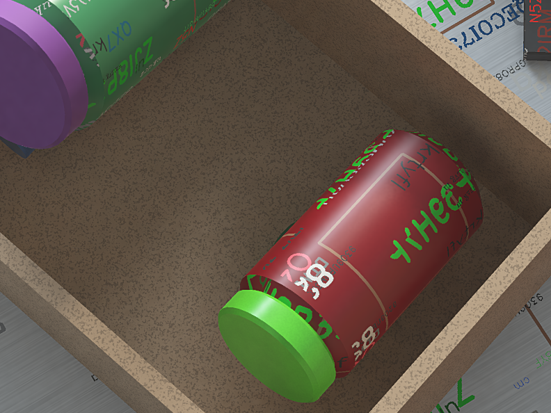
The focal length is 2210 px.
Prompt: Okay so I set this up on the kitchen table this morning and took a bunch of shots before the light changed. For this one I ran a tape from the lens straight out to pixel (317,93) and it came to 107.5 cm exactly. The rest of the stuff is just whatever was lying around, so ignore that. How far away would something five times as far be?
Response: 537.5 cm

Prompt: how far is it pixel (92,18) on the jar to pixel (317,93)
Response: 20.2 cm

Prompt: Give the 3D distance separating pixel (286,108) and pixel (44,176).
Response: 12.2 cm

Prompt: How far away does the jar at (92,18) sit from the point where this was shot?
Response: 89.7 cm

